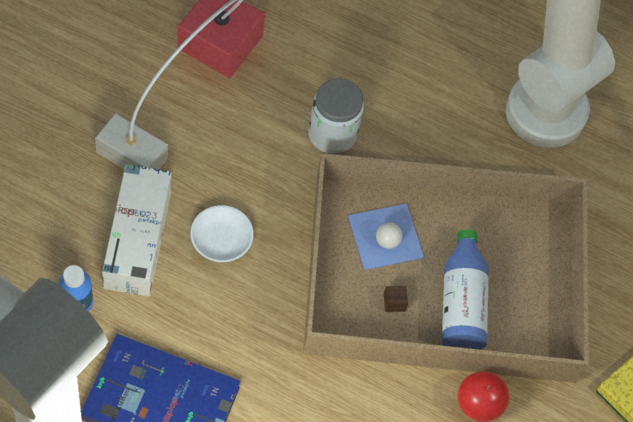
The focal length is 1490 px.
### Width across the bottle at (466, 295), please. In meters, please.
The true width of the bottle at (466, 295) is 0.06 metres.

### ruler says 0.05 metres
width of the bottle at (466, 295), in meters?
The bottle at (466, 295) measures 0.05 metres across.

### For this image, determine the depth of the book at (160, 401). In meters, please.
The scene depth at the book at (160, 401) is 1.71 metres.

